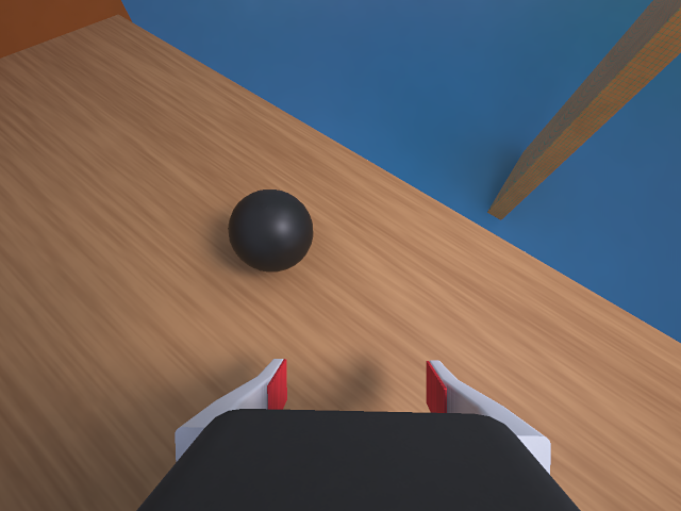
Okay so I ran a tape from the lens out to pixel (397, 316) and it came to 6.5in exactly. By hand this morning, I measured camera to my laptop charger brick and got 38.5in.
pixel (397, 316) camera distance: 6.5in.
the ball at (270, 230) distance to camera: 5.3in.
